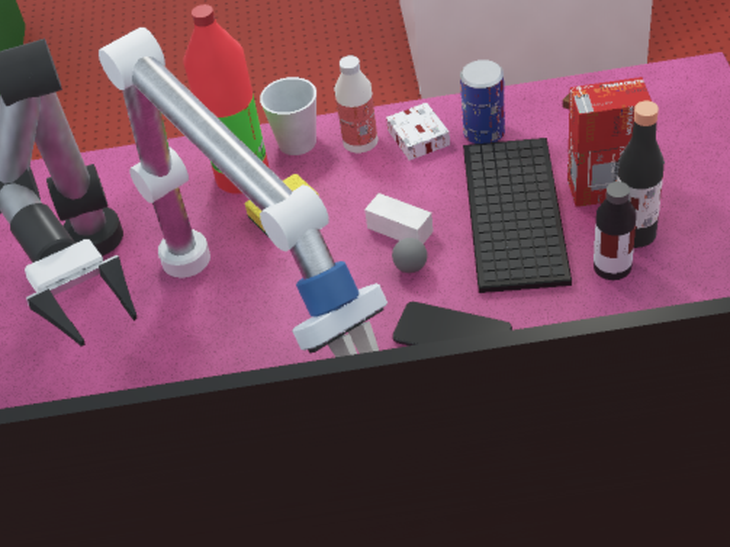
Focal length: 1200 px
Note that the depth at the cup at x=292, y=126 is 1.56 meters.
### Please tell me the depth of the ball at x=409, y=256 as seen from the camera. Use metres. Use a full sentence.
The camera sees the ball at x=409, y=256 at a depth of 1.41 meters.

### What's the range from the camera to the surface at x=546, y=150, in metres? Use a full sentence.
Along the camera's viewing axis, the surface at x=546, y=150 is 1.54 meters out.

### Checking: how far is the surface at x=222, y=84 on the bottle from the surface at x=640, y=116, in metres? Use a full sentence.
The 3D distance between the surface at x=222, y=84 on the bottle and the surface at x=640, y=116 comes to 0.49 meters.

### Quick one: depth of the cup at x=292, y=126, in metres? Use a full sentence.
The distance from the camera to the cup at x=292, y=126 is 1.56 meters.

